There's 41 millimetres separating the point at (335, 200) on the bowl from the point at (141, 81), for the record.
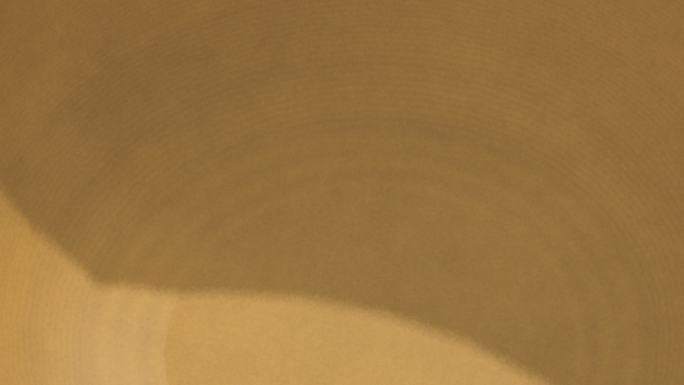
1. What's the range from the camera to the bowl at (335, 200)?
roughly 1023 millimetres
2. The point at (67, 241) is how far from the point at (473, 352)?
roughly 75 millimetres
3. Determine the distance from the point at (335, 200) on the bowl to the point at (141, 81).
41 millimetres
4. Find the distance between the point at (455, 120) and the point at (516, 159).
roughly 14 millimetres
